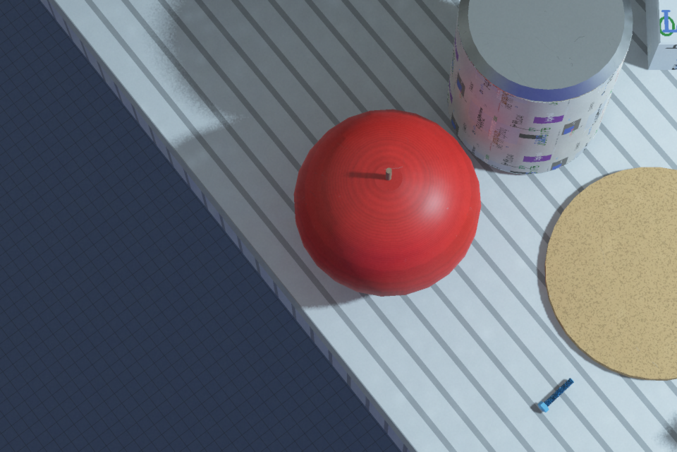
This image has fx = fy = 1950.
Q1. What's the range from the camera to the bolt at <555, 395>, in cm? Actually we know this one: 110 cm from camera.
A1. 110cm.

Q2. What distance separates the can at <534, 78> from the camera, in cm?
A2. ~101.1cm.

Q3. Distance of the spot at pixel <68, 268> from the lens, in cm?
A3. ~215.9cm.

